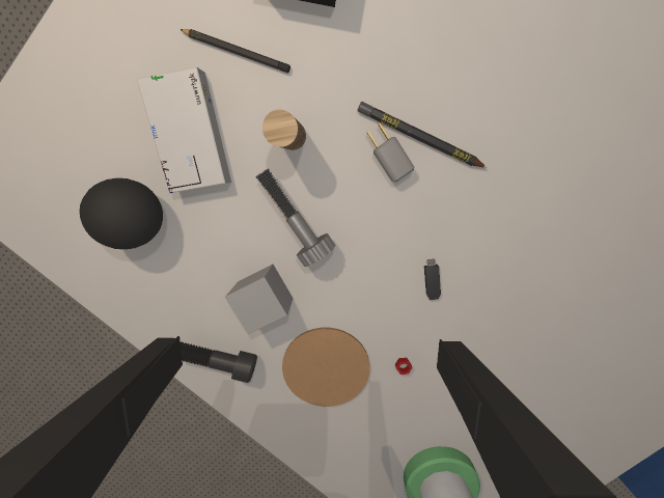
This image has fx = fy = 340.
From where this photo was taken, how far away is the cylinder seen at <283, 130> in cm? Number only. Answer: 26.1
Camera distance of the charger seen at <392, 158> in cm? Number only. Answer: 31.5
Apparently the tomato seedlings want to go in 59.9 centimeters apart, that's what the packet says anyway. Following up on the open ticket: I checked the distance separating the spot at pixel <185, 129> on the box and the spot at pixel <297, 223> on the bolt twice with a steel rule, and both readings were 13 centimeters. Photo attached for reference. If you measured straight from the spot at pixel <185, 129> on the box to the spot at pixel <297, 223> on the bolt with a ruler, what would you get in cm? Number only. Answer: 13
